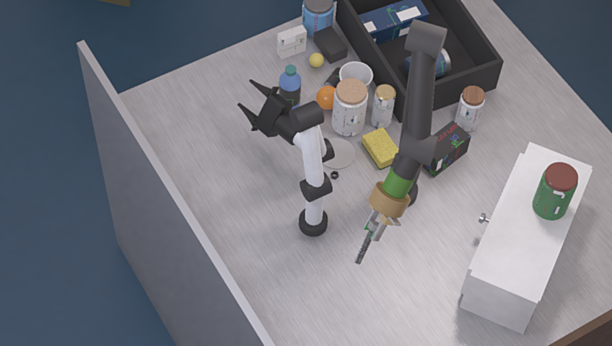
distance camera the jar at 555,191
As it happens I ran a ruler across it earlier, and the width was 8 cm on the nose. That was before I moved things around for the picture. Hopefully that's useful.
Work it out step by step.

True span = 8.0 cm (your figure)
Edges: (539, 183), (572, 198)
Span in pixels = √((572 − 539)² + (198 − 183)²) = 36 px
Focal length ≈ 1130 px
Distance from the camera = focal length × true span / span in pixels = 1130 × 8.0 / 36 = 251.1 cm
